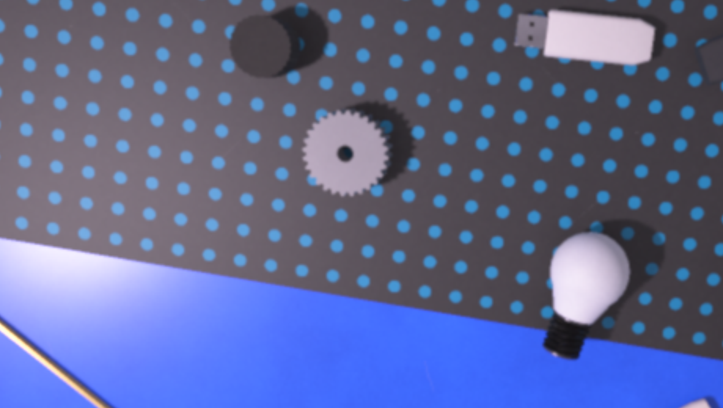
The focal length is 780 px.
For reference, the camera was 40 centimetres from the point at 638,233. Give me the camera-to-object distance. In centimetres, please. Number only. 40
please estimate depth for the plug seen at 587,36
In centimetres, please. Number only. 37.7
